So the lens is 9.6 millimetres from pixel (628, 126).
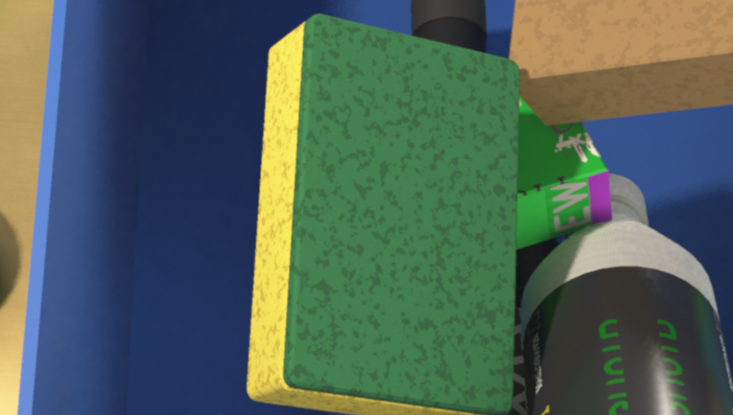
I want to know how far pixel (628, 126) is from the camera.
That 9.6 millimetres doesn't fit this picture. I'd estimate 722 millimetres.
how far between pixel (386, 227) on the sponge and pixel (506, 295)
Roughly 44 millimetres.
